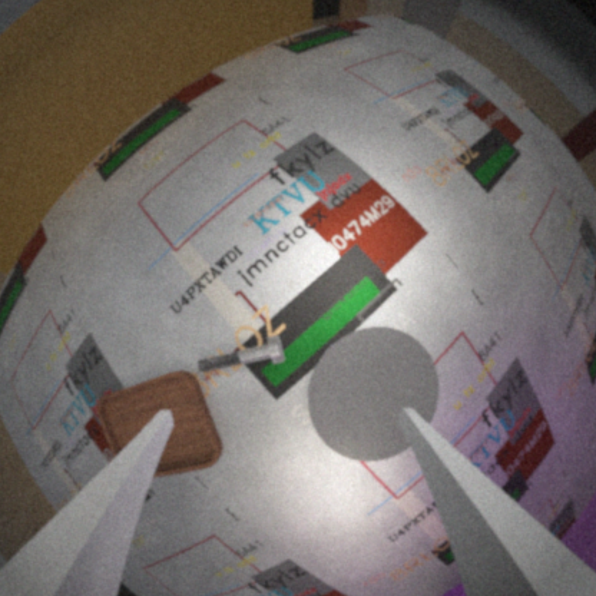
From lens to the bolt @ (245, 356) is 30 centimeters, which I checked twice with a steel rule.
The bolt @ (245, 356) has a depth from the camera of 30 centimeters.
